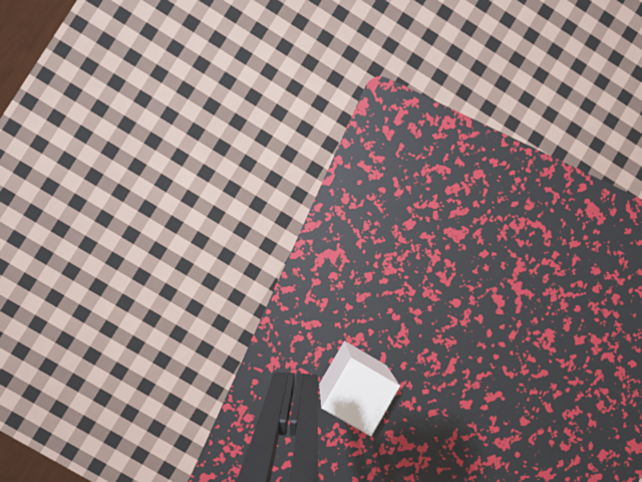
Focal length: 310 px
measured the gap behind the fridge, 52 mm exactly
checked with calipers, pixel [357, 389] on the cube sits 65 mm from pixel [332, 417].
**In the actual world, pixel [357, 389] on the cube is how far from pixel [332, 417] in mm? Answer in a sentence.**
From pixel [357, 389] on the cube to pixel [332, 417] it is 65 mm.

